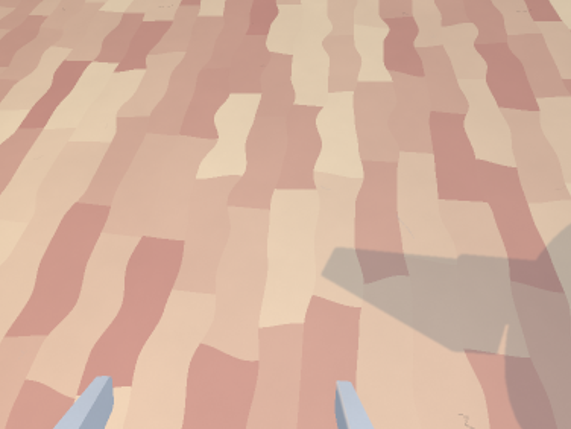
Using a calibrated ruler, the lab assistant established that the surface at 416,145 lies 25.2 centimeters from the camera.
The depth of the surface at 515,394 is 17 centimeters.
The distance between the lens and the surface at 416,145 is 25.2 centimeters.
